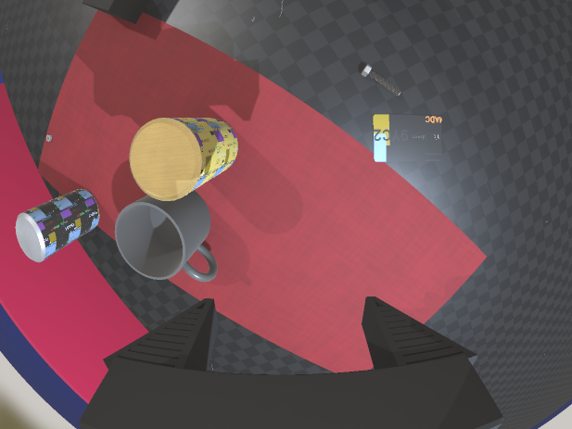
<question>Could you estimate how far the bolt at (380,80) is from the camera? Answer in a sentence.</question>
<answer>It's 264 mm away.</answer>
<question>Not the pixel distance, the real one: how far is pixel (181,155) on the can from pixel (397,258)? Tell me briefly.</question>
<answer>Just about 284 mm.</answer>
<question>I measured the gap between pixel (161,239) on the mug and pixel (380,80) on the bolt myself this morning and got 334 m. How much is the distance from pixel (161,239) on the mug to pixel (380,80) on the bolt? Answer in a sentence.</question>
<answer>That 334 m doesn't fit this picture. I'd estimate 334 mm.</answer>
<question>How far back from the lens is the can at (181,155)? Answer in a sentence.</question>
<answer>It's roughly 192 mm from the lens.</answer>
